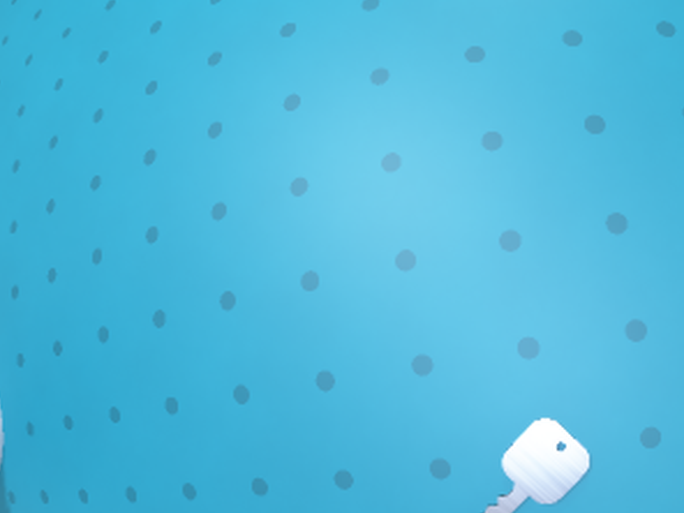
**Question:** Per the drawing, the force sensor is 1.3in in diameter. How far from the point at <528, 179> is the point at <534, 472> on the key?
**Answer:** 4.4in

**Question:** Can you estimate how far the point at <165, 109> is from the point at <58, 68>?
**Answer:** 4.7in

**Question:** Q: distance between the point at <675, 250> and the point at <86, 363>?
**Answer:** 11.1in

